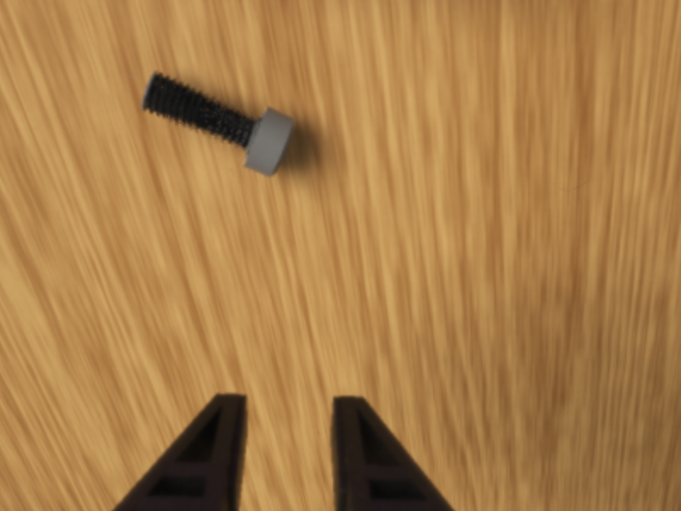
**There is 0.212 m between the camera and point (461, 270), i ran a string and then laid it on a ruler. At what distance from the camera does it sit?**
0.212 m.

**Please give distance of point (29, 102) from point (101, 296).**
About 0.068 m.

